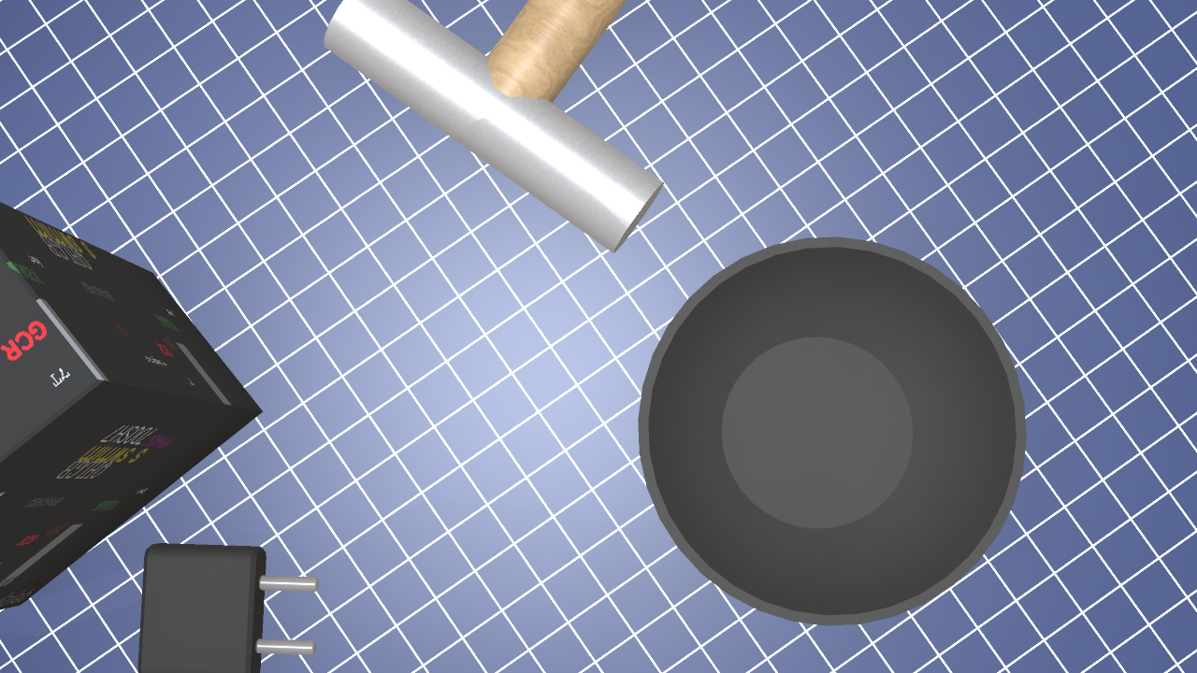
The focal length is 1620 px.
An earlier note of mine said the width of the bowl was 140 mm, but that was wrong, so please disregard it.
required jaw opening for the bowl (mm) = 112
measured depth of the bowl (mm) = 500
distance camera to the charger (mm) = 481
